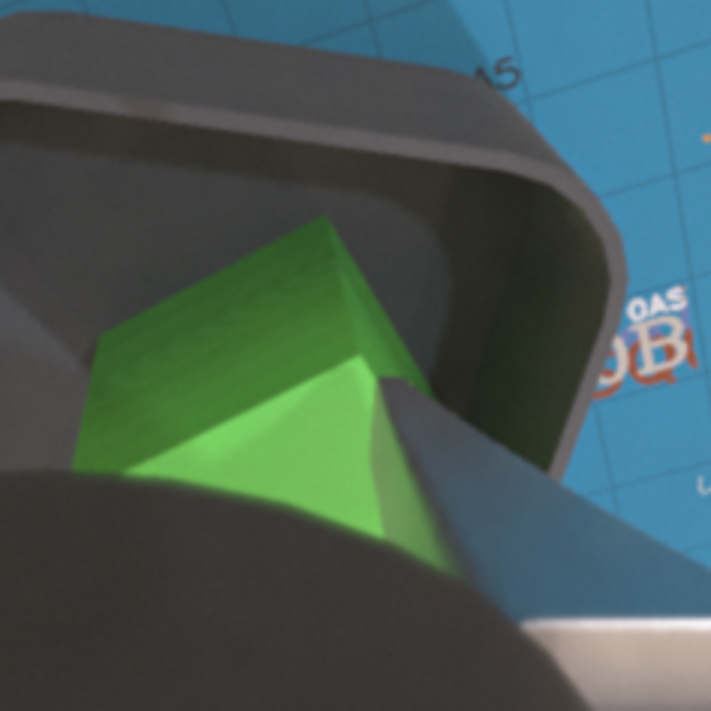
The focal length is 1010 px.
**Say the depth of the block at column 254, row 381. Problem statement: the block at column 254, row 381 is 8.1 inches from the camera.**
8.1 inches

